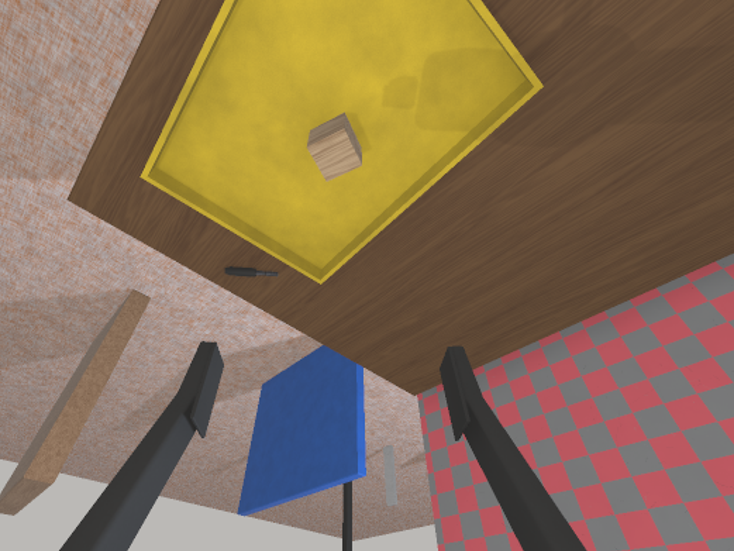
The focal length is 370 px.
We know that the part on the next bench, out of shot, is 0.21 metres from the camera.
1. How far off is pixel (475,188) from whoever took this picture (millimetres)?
427
